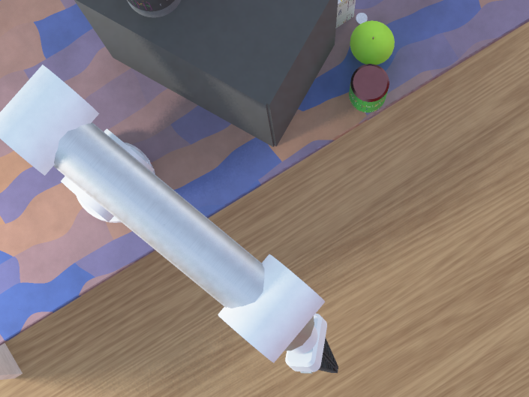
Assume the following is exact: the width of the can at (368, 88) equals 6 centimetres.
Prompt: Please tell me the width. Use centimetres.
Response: 6 centimetres

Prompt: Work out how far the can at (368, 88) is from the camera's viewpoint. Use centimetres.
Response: 236 centimetres

